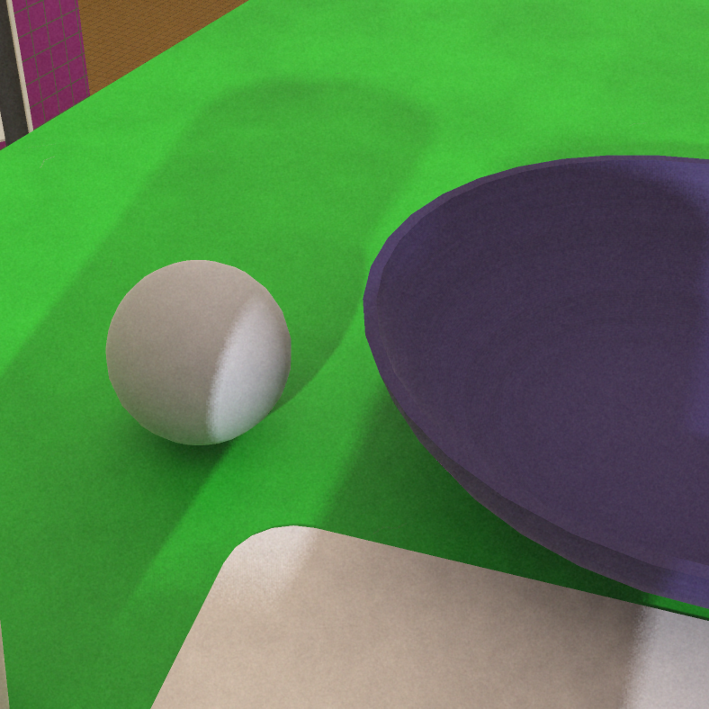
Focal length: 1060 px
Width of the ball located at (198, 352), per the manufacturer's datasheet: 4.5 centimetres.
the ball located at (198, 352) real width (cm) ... 4.5
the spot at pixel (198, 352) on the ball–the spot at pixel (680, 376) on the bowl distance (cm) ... 13.7
